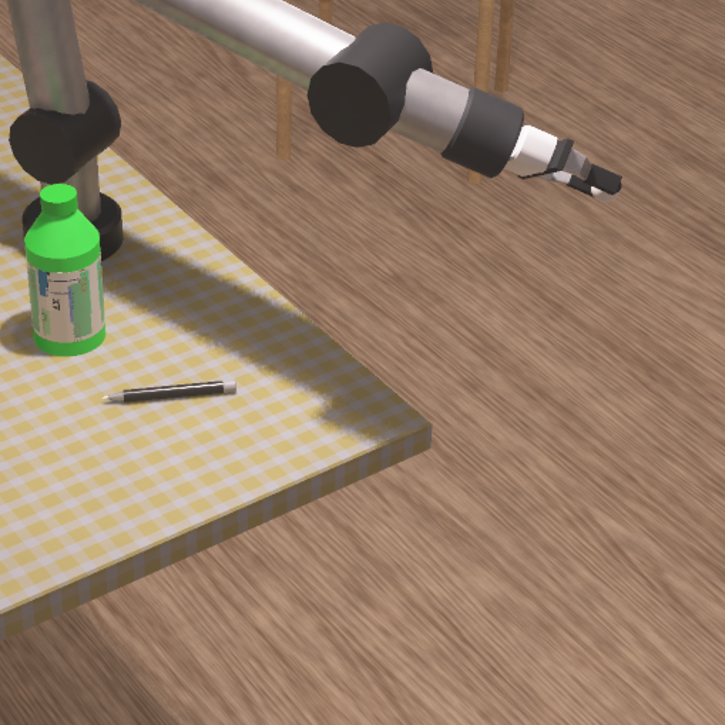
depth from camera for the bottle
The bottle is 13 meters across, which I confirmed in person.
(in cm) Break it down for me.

13 meters can't be right, so I'll go by the picture.
Actual size ≈ 6.2 cm
Edge pixels: (27, 273), (101, 267)
Apparent size = √((101 − 27)² + (273 − 267)²) = 74 px
Focal length ≈ 1840 px
Depth = focal length × actual size ÷ apparent size = 1840 × 6.2 ÷ 74 = 154.2 cm
